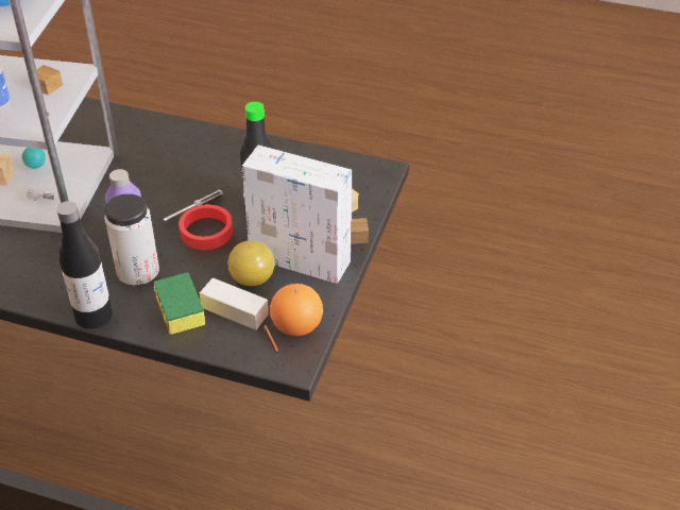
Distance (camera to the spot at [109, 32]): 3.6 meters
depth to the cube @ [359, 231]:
1.61 meters
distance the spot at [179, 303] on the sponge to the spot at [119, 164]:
0.41 meters
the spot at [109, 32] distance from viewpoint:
3.6 meters
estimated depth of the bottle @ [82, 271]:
1.41 meters
